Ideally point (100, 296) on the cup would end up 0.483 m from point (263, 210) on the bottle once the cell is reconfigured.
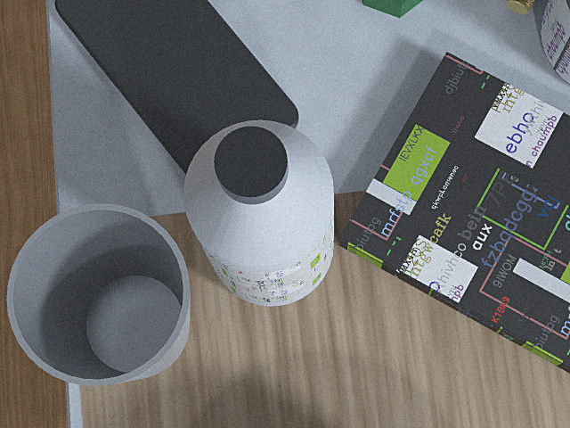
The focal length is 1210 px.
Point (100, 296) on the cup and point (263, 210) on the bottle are 0.175 m apart.
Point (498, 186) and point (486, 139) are 0.027 m apart.
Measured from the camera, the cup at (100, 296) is 0.652 m away.
